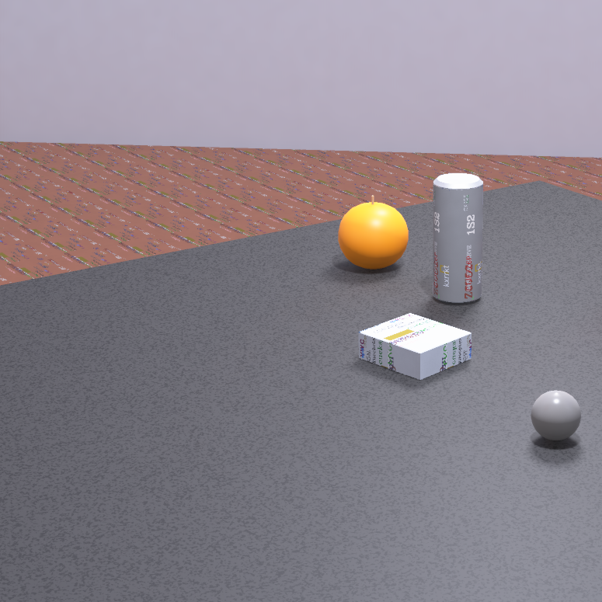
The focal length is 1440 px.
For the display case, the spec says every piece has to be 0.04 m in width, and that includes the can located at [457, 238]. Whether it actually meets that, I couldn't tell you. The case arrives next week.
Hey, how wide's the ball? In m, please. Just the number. 0.04
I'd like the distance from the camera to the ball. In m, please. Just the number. 1.21
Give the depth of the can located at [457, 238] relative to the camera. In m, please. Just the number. 1.52
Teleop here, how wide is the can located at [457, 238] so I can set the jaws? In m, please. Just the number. 0.05
